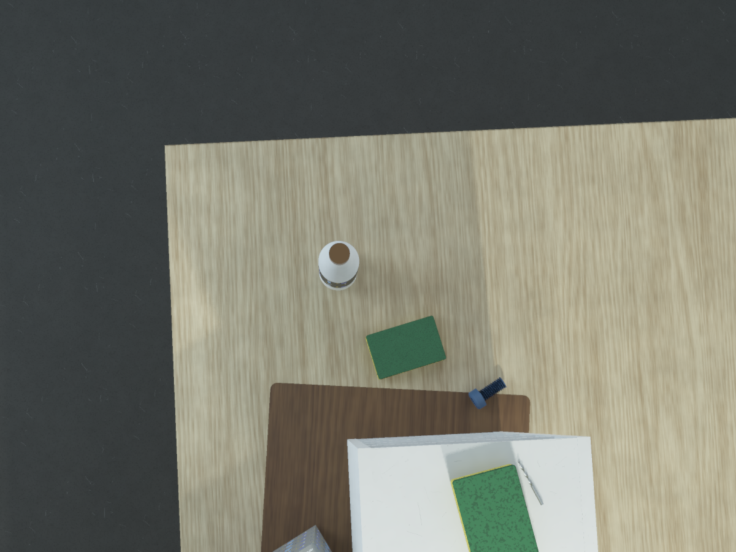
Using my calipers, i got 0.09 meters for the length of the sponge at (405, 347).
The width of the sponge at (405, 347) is 0.06 meters.
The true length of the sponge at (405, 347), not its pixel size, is 0.09 meters.
